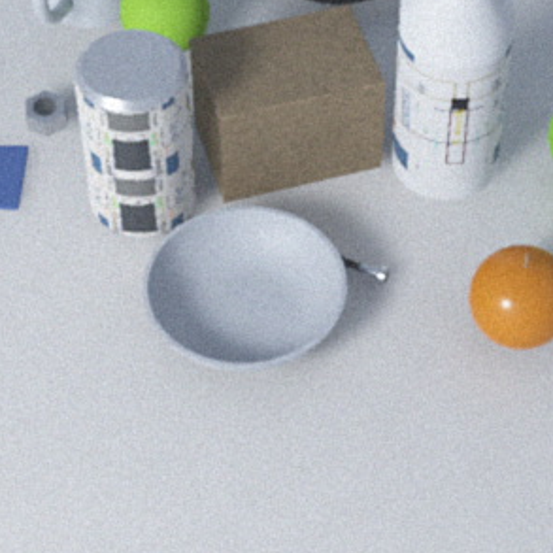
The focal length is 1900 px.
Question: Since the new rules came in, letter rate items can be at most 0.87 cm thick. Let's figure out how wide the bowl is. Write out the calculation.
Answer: Depth ~ 112.5 cm
Opposite edges: (142, 288), (346, 288)
Apparent size = 346 - 142 = 204 px
Real size = depth * apparent size / focal length = 112.5 * 204 / 1900 = 12.1 cm
